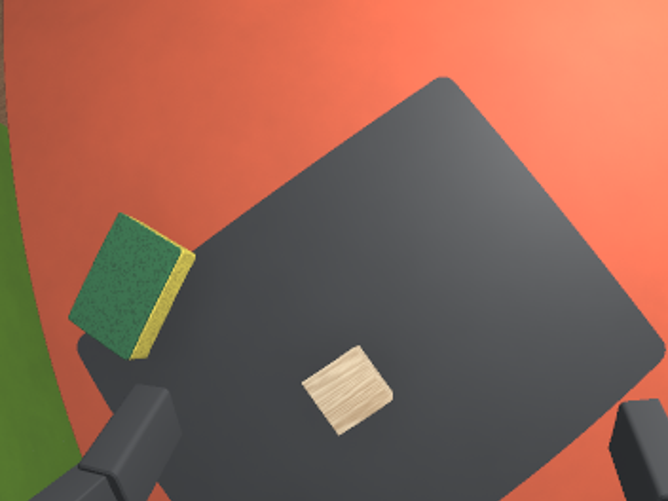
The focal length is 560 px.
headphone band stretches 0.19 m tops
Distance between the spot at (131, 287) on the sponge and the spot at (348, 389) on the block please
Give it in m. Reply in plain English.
approx 0.177 m
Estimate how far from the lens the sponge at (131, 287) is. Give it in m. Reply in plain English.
About 0.407 m from the camera.
